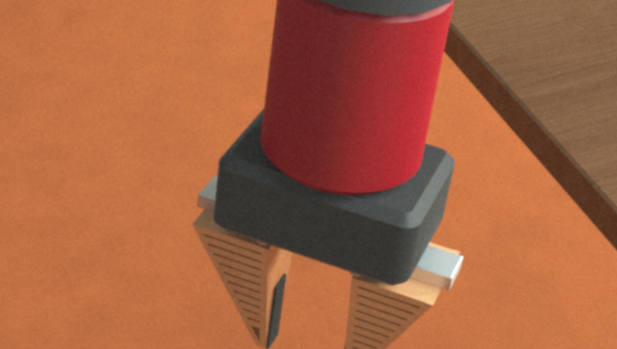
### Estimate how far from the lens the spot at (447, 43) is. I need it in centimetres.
Close to 95.2 cm.

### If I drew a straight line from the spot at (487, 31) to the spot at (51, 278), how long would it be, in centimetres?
approx 99.3 cm

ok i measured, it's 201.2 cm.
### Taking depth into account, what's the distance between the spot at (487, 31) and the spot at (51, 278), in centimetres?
The stated value is 201.2 cm.

